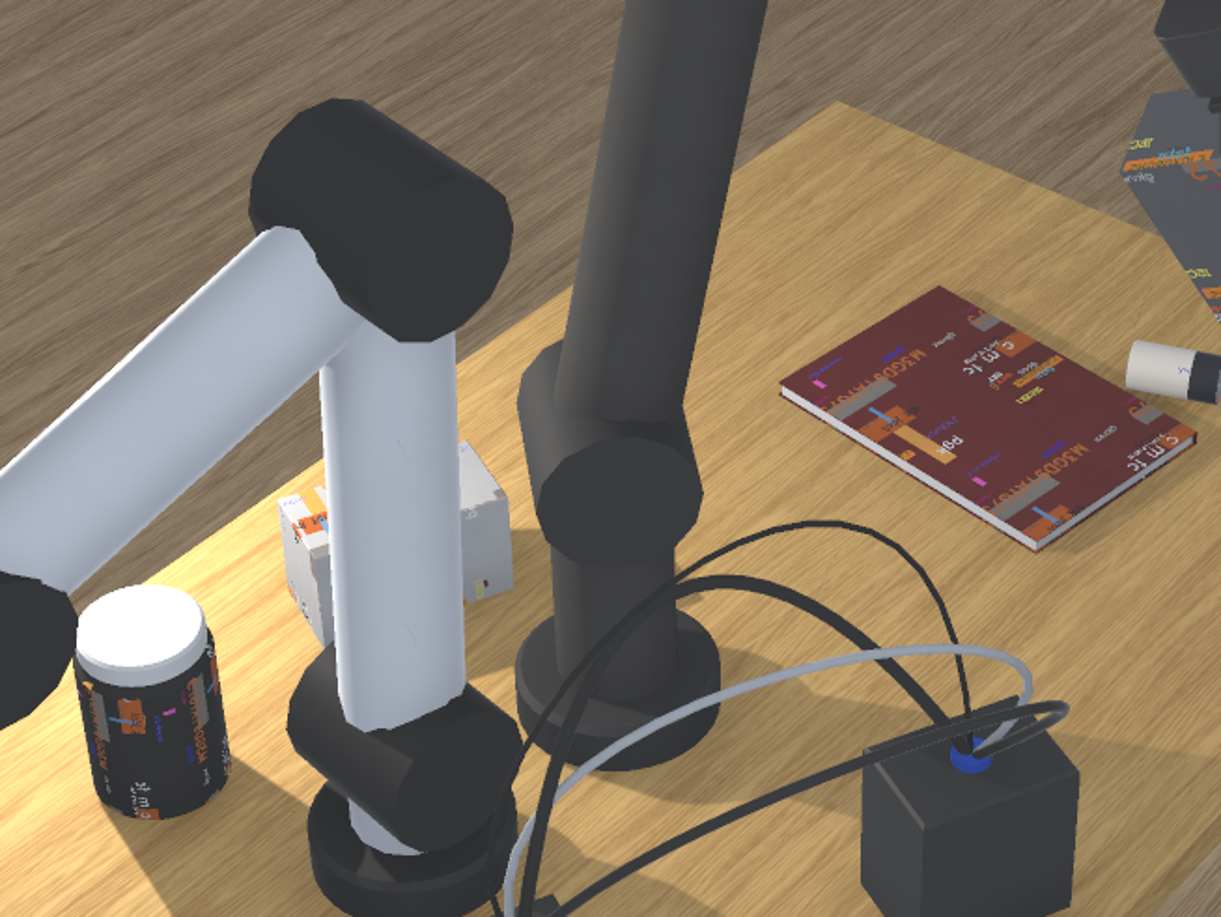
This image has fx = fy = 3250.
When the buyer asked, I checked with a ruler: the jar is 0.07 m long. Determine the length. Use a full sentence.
The true length of the jar, not its pixel size, is 0.07 m.

